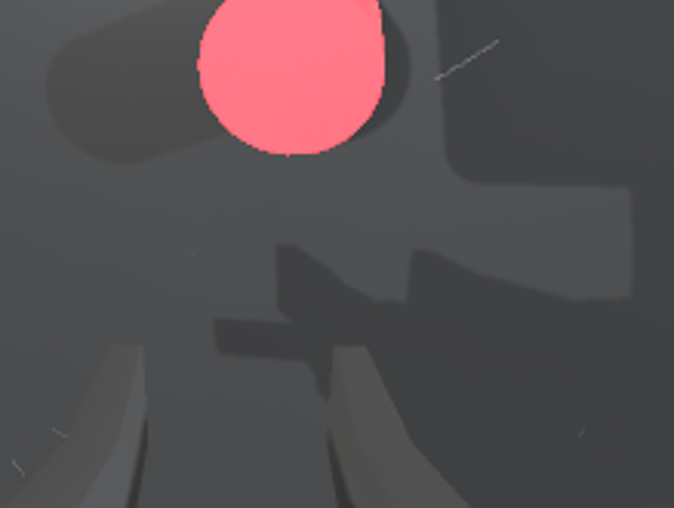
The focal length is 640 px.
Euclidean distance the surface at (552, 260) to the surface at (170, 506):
15 centimeters
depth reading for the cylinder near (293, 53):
11 centimeters
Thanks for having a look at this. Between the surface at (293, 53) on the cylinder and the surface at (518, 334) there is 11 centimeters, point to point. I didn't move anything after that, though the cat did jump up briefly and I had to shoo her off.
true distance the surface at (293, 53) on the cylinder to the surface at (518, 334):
11 centimeters
